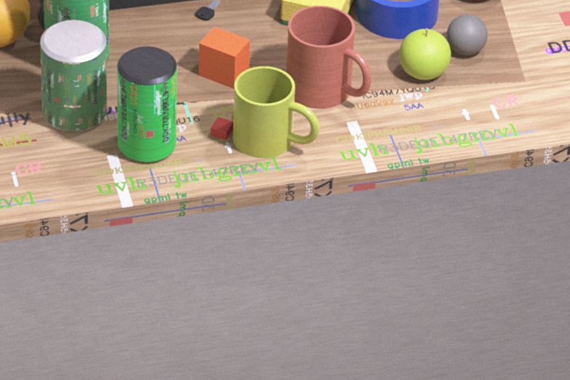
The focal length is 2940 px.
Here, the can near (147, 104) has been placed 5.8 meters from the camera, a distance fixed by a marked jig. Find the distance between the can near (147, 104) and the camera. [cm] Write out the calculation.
Distance from the camera: about 580.0 cm (given)
So the depth is 580.0 cm.
